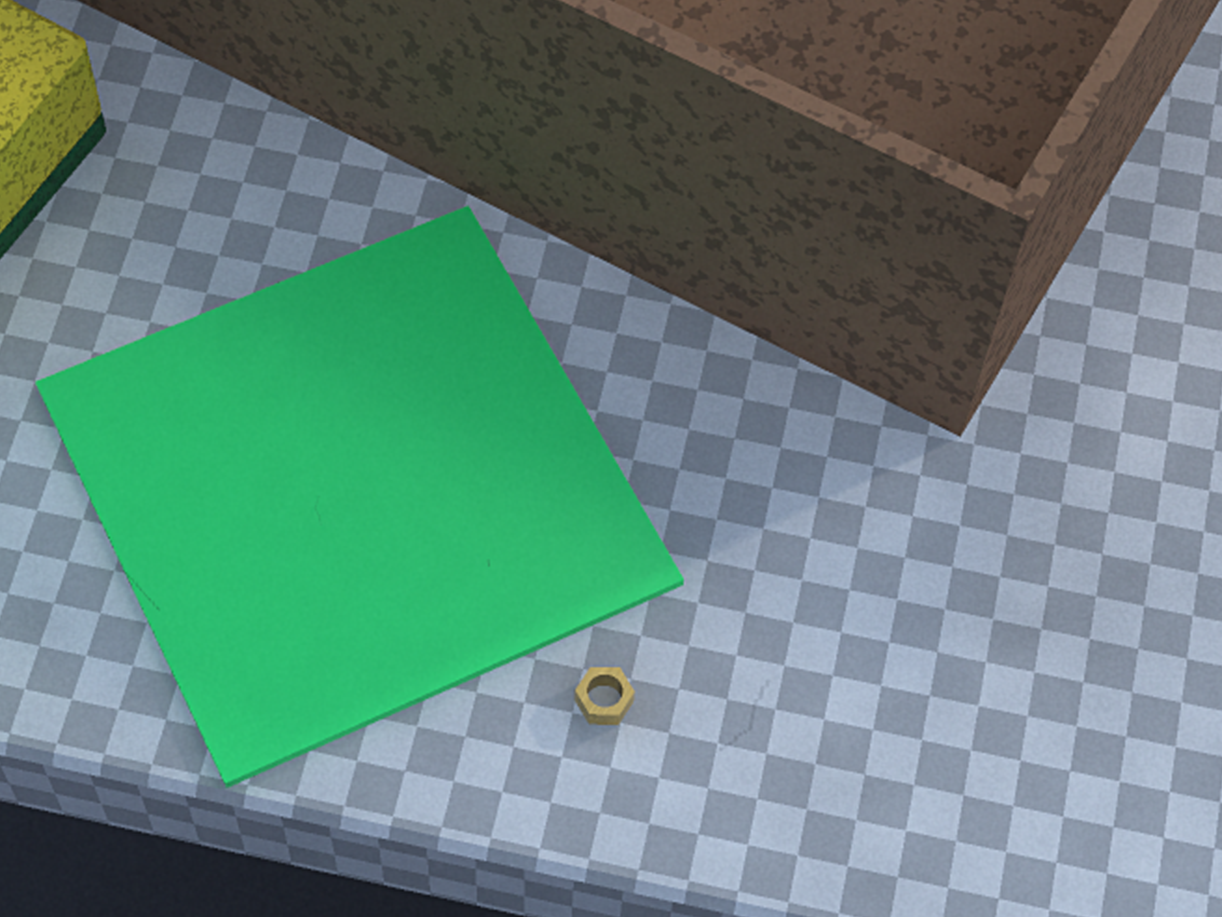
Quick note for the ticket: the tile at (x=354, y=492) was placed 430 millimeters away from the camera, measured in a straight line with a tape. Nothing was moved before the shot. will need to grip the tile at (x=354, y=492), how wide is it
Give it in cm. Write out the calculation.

Distance: about 43.0 cm (given)
Opposite edges: (131, 584), (572, 388)
Span in the image = sqrt((572 - 131)^2 + (584 - 388)^2) = 483 px
Focal length: about 2590 px
True span = distance * span in the image / focal length = 43.0 * 483 / 2590 = 8.0 cm
